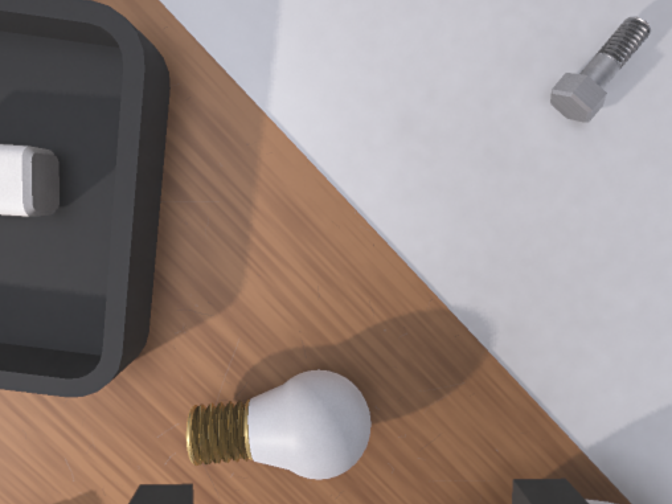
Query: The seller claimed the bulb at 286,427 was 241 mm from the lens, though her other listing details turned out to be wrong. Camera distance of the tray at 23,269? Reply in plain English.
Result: About 214 mm.
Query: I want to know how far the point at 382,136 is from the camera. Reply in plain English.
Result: It's roughly 219 mm from the lens.
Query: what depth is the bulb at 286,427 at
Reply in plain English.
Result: Estimated at 190 mm.
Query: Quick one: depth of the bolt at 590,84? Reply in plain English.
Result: I'd say 203 mm.
